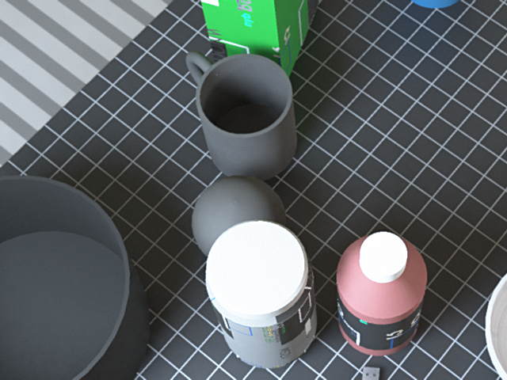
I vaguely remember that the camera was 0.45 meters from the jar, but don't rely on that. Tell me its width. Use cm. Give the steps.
Distance from the camera ~ 69.1 cm
Endpoints: (210, 298), (314, 289)
Apparent span = sqrt((314 - 210)**2 + (298 - 289)**2) = 104 px
Focal length ~ 1050 px
Actual span = distance from the camera * apparent span / focal length = 69.1 * 104 / 1050 = 6.8 cm
